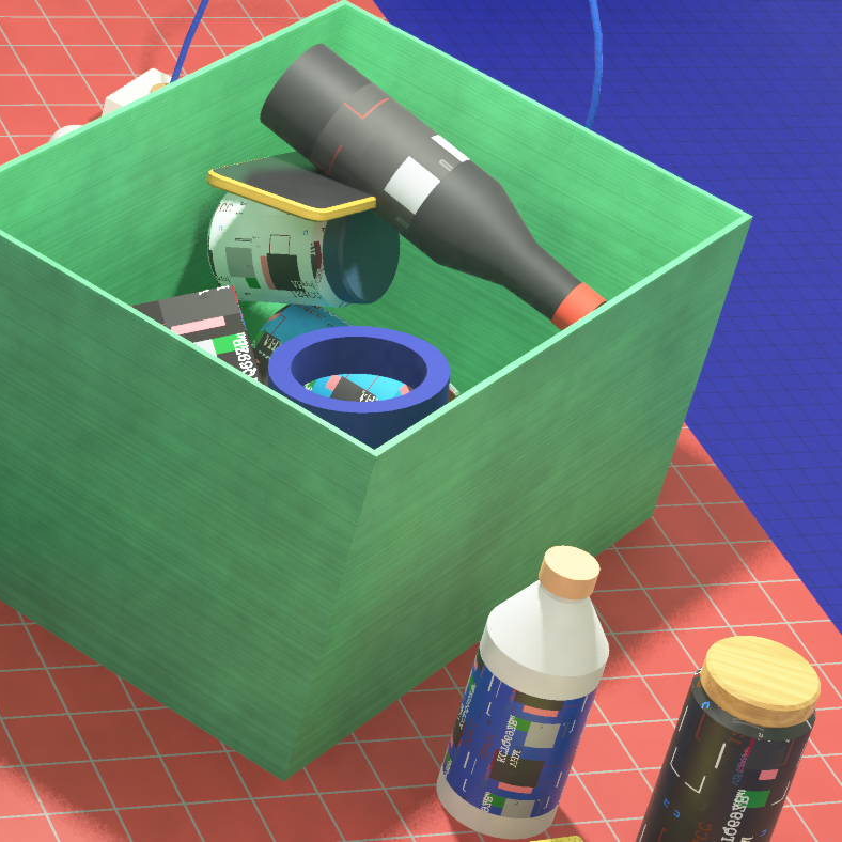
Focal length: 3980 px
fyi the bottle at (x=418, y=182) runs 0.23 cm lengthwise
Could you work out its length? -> Roughly 0.23m. The 0.23 cm figure must have the wrong number or unit.
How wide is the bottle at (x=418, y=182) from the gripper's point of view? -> 0.06m
